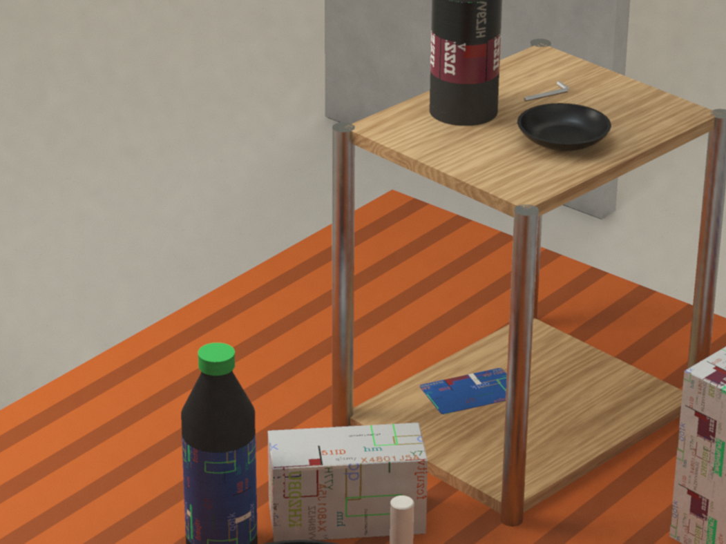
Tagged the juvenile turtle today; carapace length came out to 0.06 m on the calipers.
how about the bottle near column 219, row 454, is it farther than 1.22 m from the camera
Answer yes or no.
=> Yes.
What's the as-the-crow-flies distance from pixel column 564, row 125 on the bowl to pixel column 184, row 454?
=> Approximately 0.43 m.
